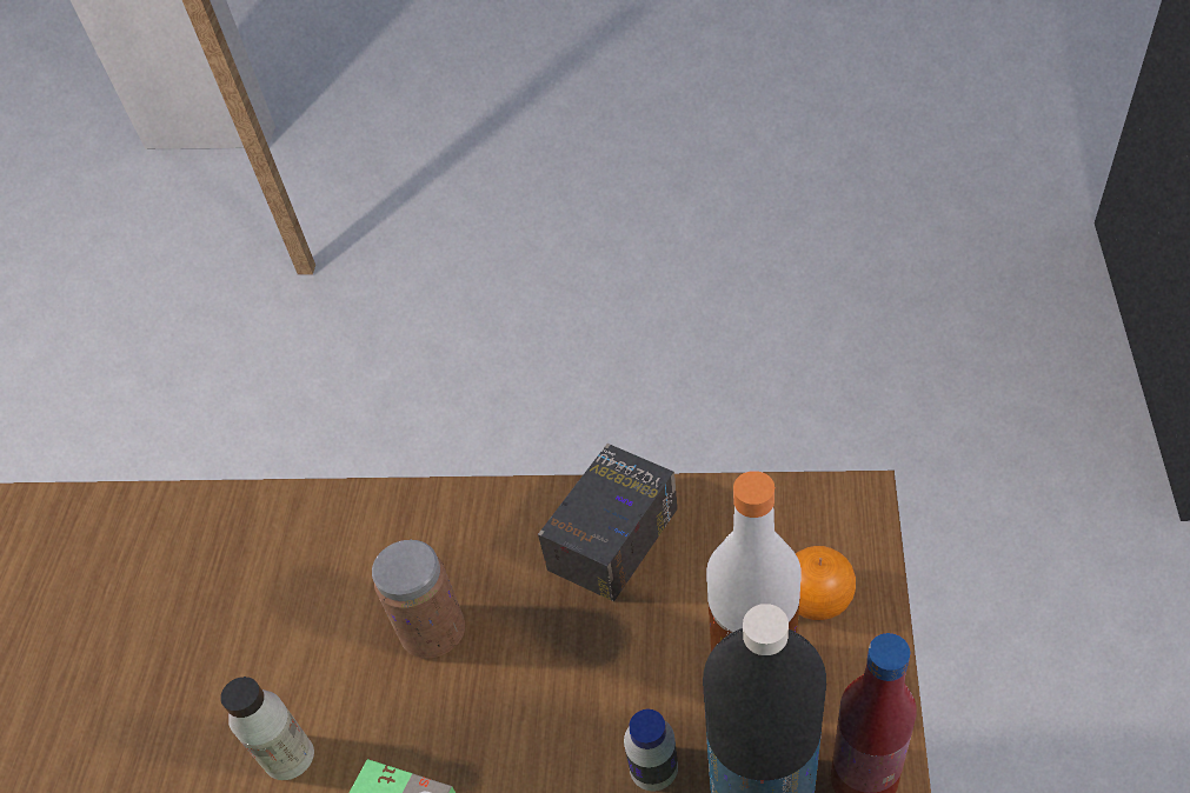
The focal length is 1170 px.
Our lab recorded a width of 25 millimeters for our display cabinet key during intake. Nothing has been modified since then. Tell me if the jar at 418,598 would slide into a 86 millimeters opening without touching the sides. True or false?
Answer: True.
